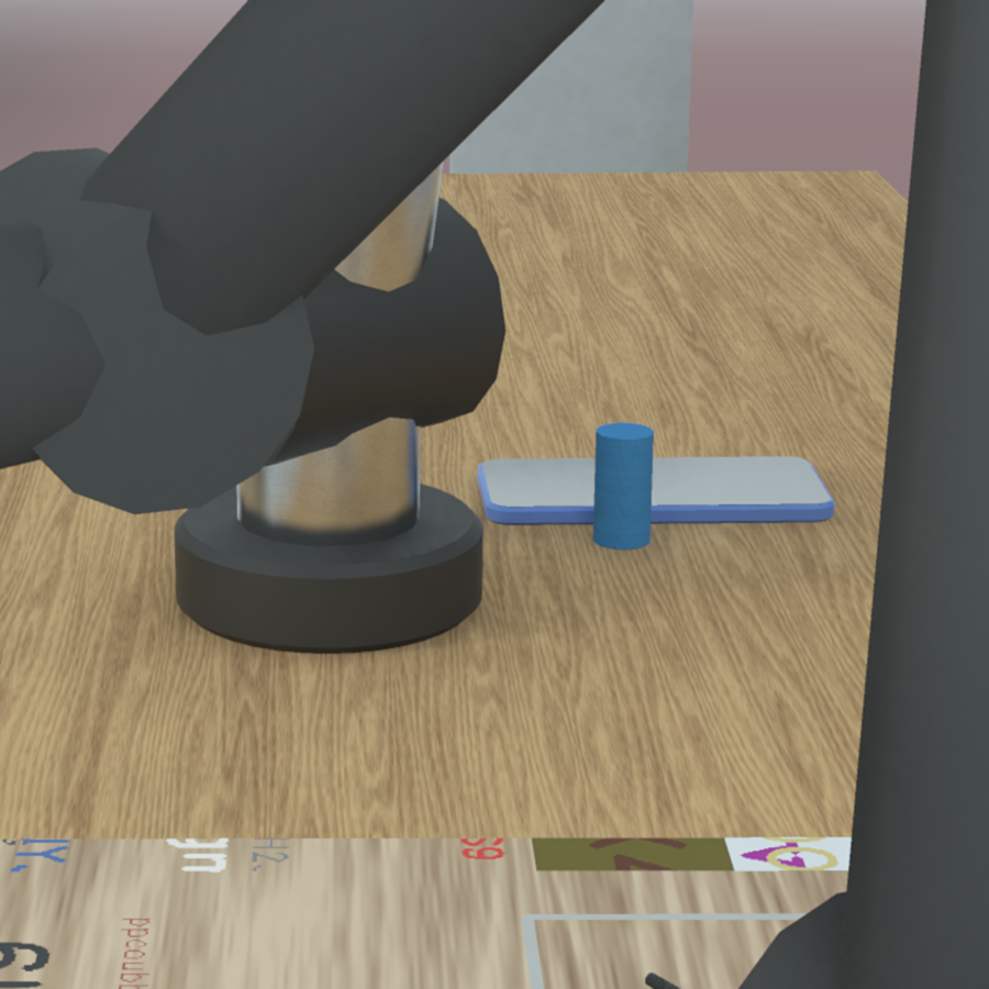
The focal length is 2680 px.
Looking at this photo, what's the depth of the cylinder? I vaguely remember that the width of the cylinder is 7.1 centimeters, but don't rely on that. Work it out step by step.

Physical span ≈ 2.3 cm
Opposite edges: (595, 485), (651, 487)
Apparent span = √((651 - 595)² + (487 - 485)²) = 56 px
Depth = focal length × physical span / apparent span = 2680 × 2.3 / 56 = 110.1 cm
